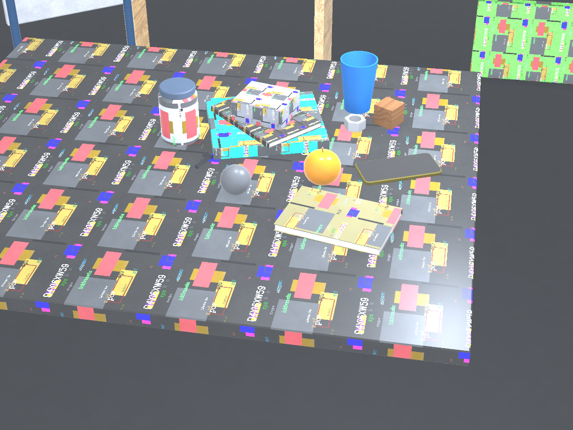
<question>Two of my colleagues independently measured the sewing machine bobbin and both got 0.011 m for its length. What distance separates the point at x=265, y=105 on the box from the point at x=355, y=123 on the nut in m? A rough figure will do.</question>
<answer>Estimated: 0.2 m.</answer>
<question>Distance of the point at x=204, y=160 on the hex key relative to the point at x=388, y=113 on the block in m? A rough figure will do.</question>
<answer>Roughly 0.4 m in a straight line.</answer>
